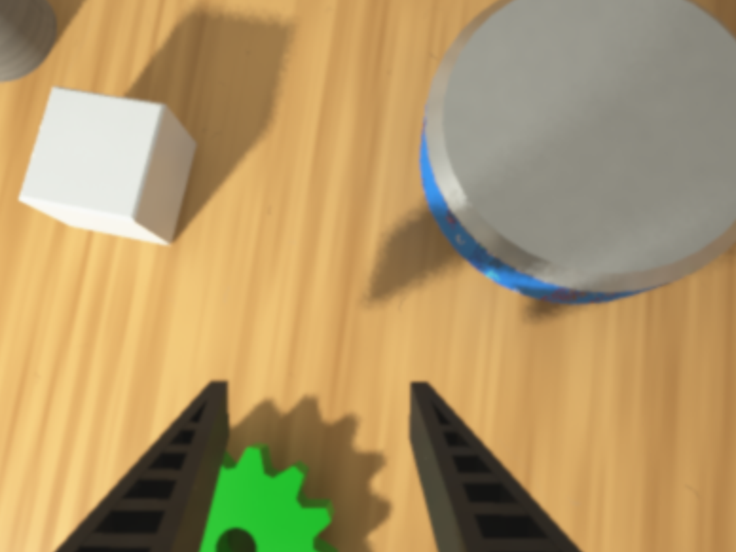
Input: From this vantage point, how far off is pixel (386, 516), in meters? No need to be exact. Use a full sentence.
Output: Seen from the camera, pixel (386, 516) lies at a depth of 0.19 m.
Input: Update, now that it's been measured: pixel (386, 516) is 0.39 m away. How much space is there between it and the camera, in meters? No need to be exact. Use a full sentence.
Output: The distance between the lens and pixel (386, 516) is 0.39 m.
